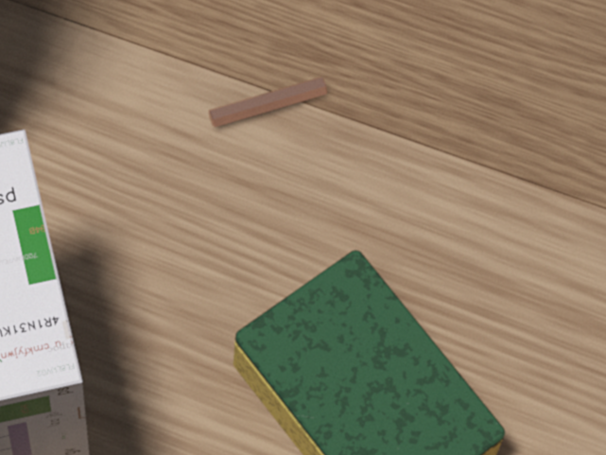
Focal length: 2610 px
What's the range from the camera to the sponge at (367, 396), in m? 1.034
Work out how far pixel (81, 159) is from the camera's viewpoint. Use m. 1.105
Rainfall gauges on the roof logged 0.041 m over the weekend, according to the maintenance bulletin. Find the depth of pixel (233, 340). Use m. 1.079
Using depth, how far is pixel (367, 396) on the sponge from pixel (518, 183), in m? 0.133
